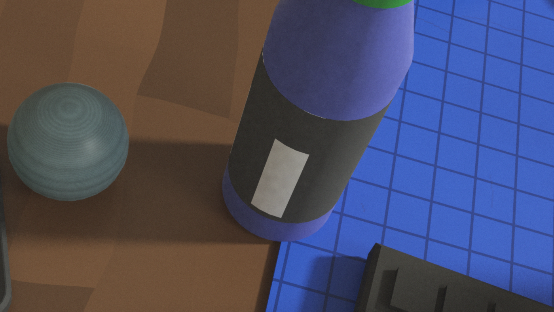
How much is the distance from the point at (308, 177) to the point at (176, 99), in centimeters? 9.1
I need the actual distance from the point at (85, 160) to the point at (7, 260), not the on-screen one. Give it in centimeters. 4.5
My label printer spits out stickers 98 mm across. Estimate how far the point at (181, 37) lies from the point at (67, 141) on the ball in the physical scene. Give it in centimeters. 10.2
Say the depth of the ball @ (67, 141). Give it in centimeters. 29.5
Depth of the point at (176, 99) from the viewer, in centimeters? 36.3
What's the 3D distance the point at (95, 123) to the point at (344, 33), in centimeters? 10.1
